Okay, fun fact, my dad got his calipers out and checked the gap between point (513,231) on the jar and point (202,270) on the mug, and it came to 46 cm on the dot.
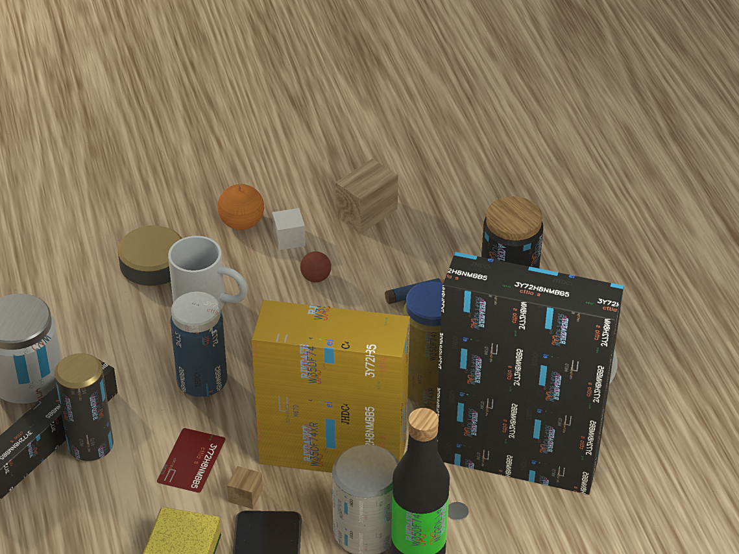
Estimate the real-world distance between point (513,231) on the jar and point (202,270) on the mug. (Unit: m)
0.46 m
